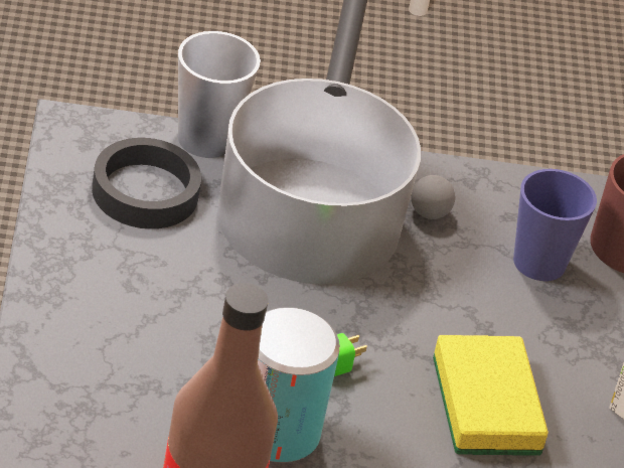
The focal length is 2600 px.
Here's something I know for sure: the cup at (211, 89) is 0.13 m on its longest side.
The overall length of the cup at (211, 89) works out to 0.13 m.
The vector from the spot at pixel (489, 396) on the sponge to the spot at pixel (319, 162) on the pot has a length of 0.38 m.
